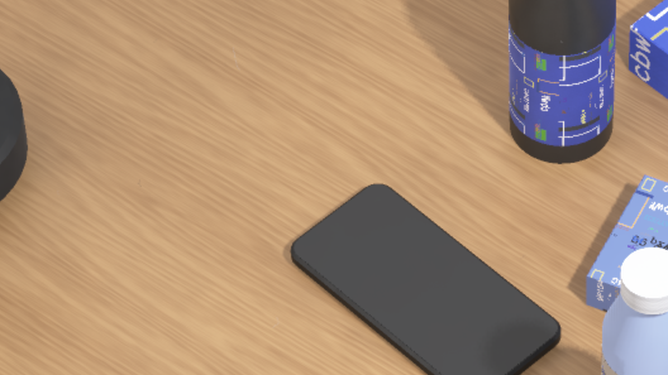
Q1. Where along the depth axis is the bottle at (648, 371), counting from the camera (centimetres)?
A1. Roughly 182 cm from the viewpoint.

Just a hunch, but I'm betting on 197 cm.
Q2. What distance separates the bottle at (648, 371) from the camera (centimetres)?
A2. Roughly 182 cm from the viewpoint.

